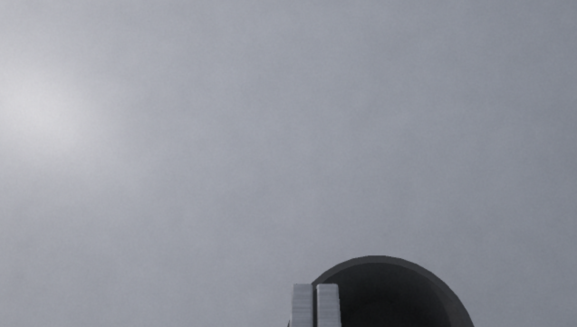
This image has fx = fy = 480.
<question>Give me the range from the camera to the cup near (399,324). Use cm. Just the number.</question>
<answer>27.8</answer>
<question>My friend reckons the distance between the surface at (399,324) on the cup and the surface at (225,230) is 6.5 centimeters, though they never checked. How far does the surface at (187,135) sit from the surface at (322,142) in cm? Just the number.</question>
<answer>10</answer>
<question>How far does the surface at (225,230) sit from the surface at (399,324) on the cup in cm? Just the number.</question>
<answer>12.7</answer>
